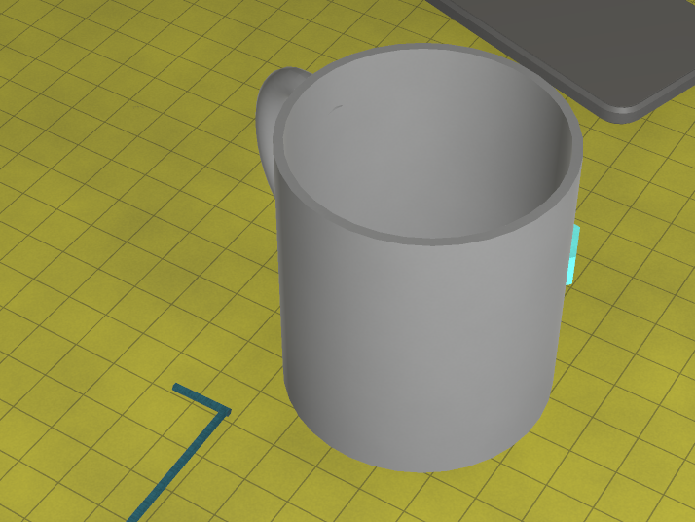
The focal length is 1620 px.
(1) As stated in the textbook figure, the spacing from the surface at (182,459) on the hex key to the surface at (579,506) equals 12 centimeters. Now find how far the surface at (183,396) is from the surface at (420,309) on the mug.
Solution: about 11 centimeters
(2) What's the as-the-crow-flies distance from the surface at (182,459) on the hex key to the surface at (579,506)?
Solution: 12 centimeters
